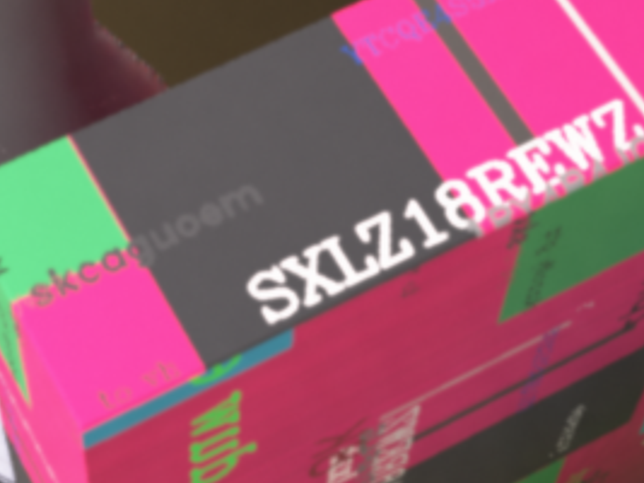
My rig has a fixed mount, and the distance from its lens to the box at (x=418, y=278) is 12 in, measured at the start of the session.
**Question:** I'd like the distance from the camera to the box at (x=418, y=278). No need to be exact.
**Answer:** 12 in.

